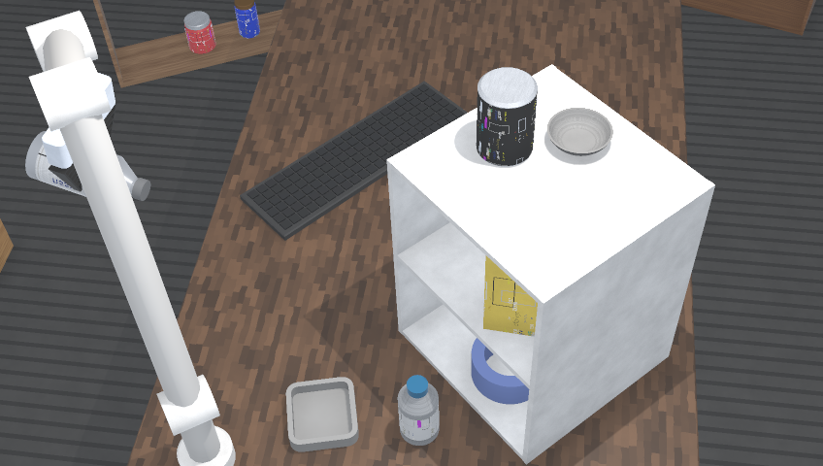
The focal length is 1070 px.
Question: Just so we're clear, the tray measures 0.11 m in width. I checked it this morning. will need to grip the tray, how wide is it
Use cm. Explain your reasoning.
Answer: Real size: about 11.0 cm (from the question)
So the width is 11.0 cm.
